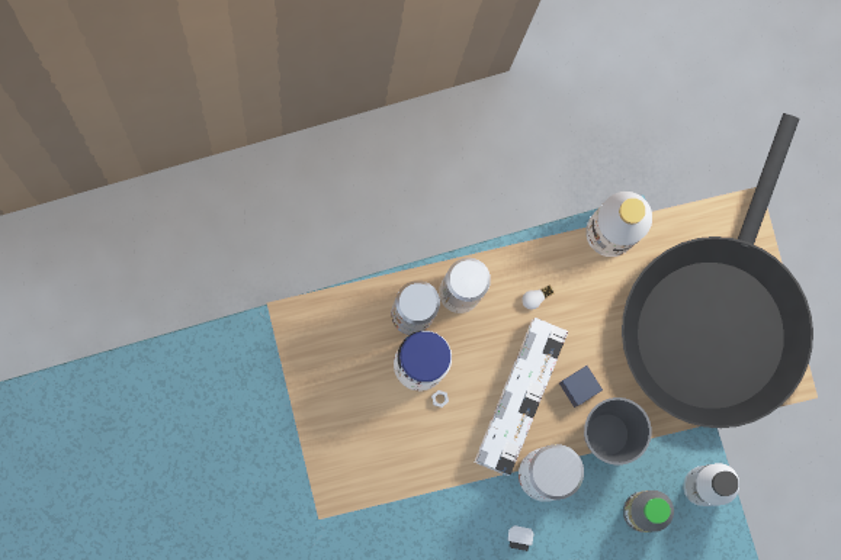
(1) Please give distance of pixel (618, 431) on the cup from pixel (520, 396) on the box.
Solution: 0.14 m.
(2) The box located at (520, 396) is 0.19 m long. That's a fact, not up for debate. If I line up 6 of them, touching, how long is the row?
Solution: 1.14 m.
